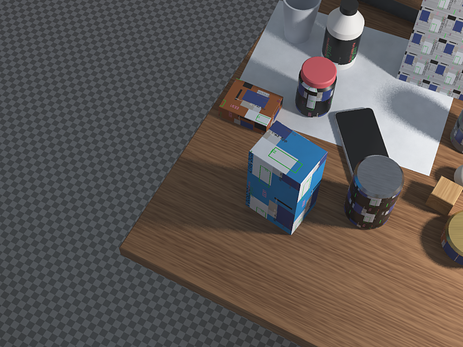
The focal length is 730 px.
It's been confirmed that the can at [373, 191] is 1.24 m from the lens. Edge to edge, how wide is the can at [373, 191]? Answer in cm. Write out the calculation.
Depth = 124.0 cm, as given
Opposite edges: (350, 183), (396, 201)
Size in the image = √((396 − 350)² + (201 − 183)²) = 49 px
Physical size = depth × size in the image ÷ focal length = 124.0 × 49 ÷ 730 = 8.3 cm
